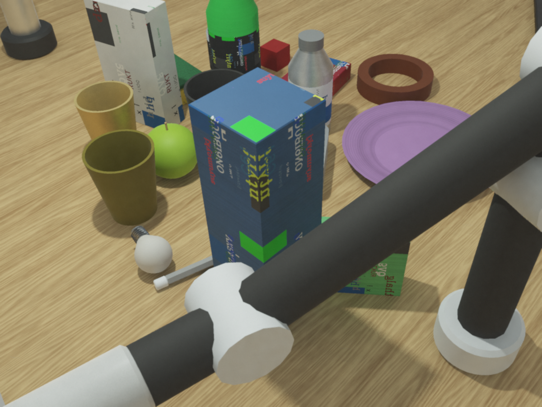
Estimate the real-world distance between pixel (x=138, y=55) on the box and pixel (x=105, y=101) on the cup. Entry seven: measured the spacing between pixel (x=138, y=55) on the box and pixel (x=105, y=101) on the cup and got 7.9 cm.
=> 7.9 cm
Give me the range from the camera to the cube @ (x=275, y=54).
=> about 96 cm
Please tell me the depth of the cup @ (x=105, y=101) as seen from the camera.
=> about 79.9 cm
